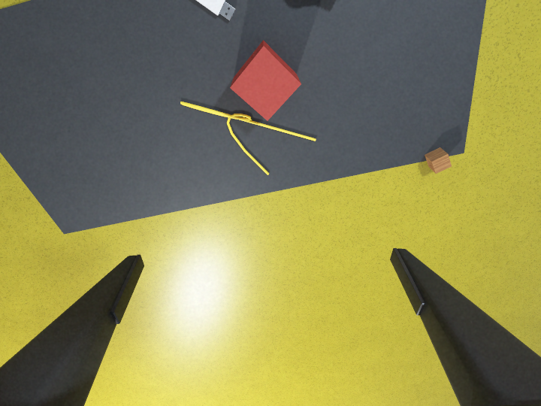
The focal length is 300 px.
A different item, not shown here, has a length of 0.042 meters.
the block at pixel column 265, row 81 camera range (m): 0.296
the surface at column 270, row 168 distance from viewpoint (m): 0.405
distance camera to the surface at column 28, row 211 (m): 0.434
